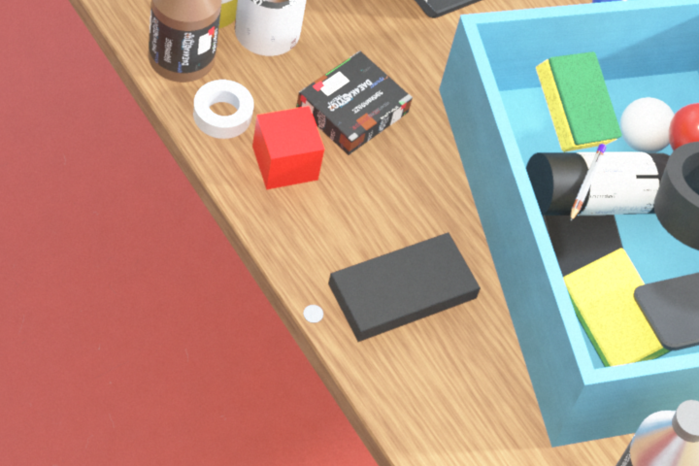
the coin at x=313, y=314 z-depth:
1.47 metres
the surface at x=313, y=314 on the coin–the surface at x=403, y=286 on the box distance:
0.09 metres
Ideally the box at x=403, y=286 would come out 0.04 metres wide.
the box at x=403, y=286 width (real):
0.07 metres
